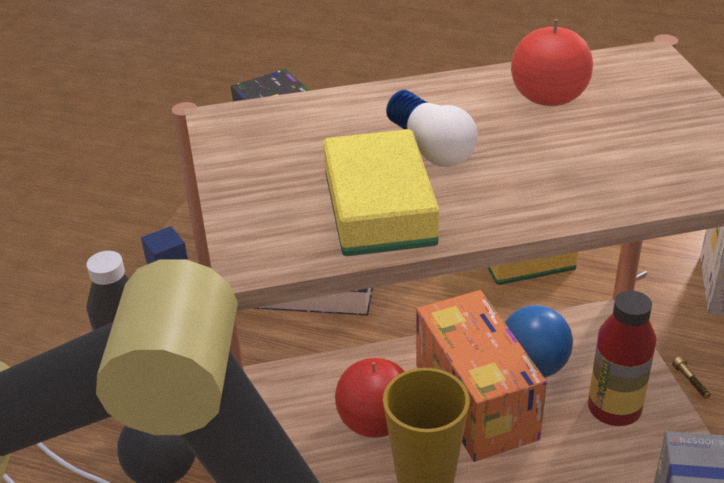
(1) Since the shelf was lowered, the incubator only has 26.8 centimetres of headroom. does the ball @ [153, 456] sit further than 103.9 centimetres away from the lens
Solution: no
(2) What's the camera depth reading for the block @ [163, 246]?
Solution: about 107.8 centimetres
